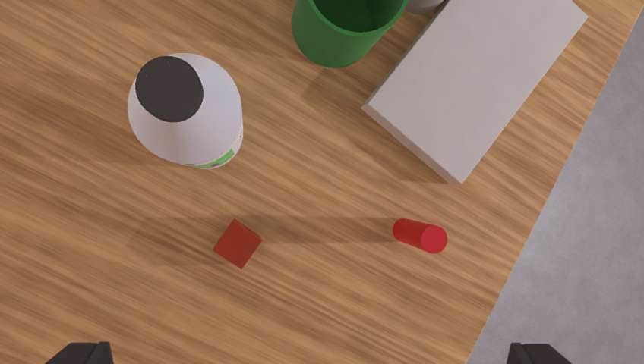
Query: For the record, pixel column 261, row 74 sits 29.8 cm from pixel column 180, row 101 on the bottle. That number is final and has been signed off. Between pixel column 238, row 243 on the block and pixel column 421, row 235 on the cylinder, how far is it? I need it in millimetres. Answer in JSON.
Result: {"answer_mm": 210}
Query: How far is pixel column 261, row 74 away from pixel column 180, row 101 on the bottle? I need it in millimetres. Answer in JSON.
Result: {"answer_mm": 298}
